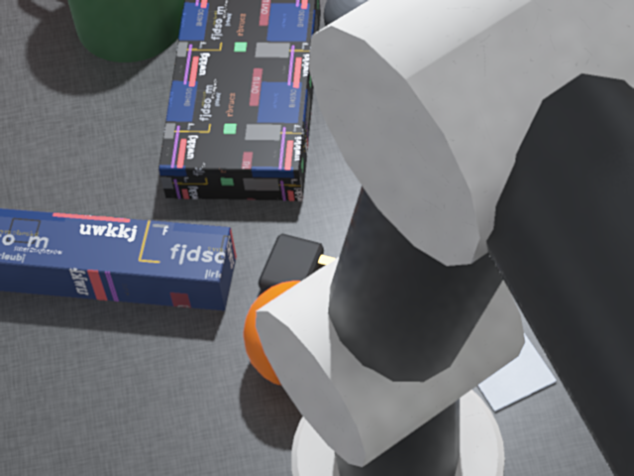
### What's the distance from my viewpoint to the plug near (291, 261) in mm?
1148 millimeters

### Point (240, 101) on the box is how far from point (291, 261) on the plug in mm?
131 millimeters

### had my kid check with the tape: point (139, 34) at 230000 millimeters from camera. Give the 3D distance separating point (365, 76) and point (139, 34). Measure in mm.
689 millimeters

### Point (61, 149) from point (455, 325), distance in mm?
529 millimeters

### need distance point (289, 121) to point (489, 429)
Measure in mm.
281 millimeters

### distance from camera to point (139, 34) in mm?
Roughly 1254 millimeters. The 230000 millimeters figure must have the wrong number or unit.

